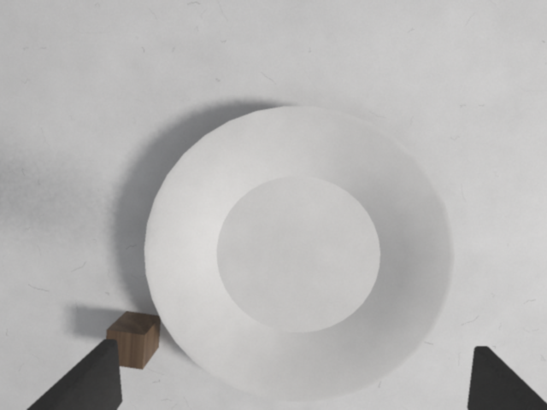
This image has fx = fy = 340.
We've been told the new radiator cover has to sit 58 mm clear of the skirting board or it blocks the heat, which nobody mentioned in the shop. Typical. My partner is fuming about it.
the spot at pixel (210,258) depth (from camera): 221 mm
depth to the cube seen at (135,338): 215 mm
